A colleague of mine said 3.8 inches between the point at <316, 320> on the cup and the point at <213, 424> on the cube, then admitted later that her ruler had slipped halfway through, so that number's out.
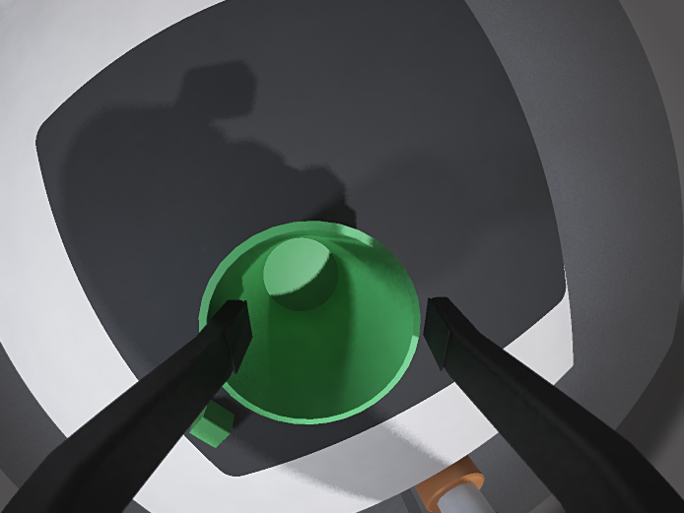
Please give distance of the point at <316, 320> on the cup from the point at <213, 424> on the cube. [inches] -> Somewhere around 4.9 inches.
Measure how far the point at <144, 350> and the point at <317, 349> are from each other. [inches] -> About 6.1 inches apart.
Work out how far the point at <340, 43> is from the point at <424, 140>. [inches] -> About 4 inches apart.
